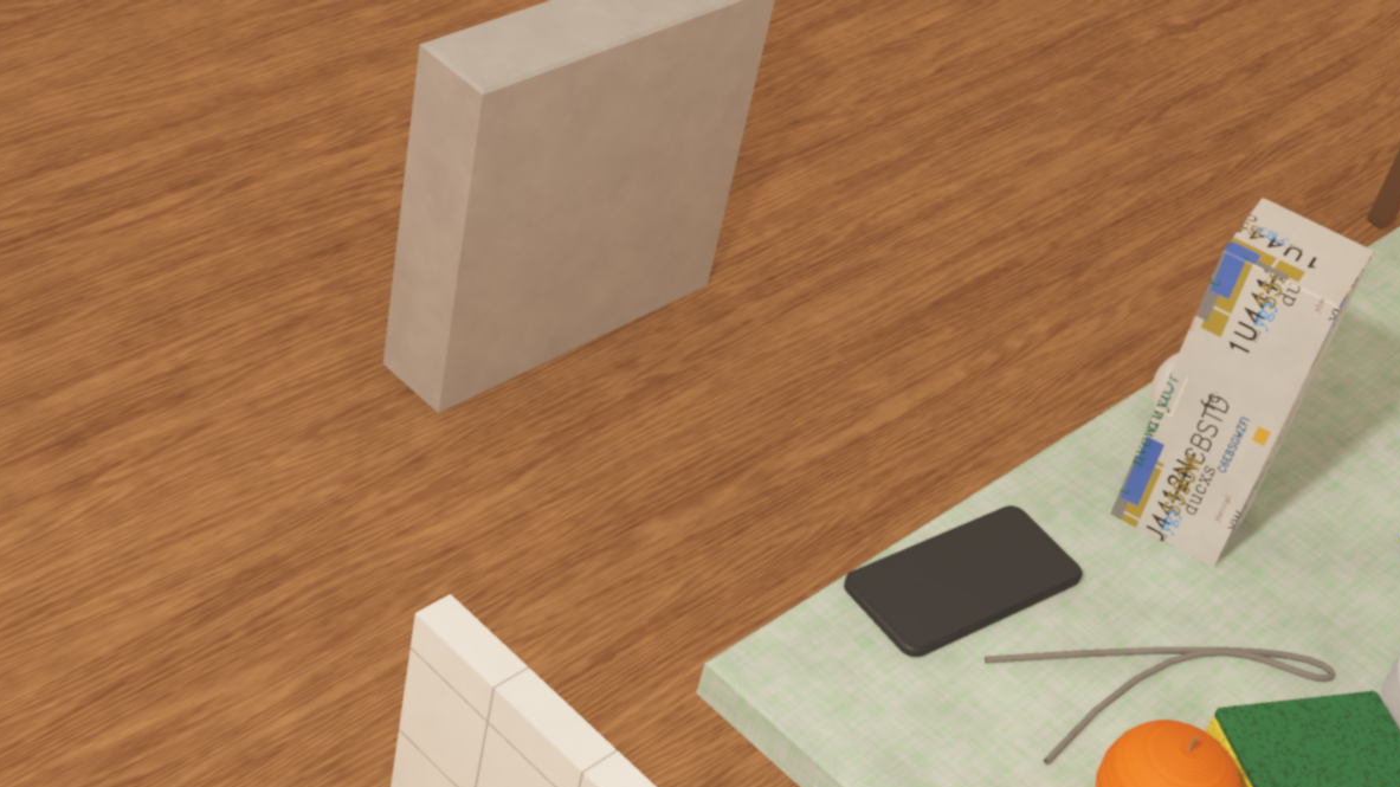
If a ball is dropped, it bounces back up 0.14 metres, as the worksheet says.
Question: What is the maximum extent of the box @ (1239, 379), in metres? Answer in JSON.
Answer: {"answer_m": 0.22}

